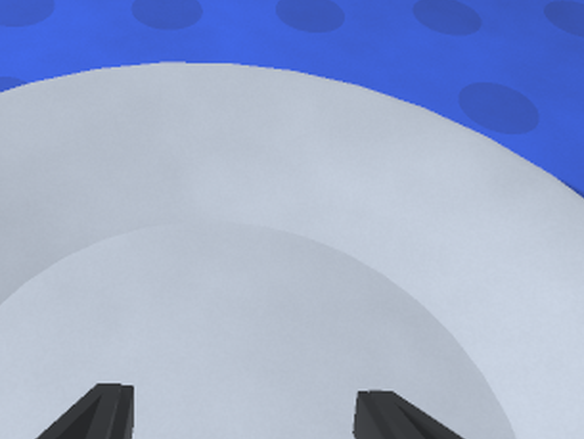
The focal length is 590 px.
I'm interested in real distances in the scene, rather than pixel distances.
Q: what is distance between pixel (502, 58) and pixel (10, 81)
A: 184 millimetres
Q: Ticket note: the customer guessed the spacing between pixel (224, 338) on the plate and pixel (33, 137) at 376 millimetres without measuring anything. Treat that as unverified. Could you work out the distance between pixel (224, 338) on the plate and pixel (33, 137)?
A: 76 millimetres
